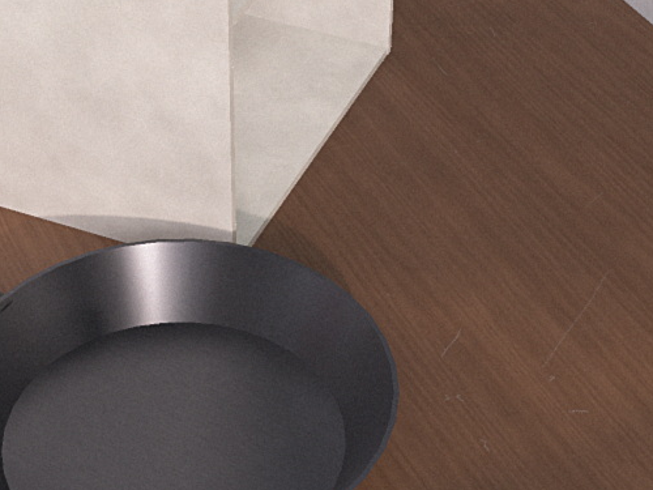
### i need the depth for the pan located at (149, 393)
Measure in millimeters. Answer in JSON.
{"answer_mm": 936}

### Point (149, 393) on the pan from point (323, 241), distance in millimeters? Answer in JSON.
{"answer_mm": 171}

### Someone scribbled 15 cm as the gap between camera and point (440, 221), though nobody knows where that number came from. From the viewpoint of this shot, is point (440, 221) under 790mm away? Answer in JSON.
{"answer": false}

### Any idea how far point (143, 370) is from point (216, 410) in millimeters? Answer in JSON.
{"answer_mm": 53}

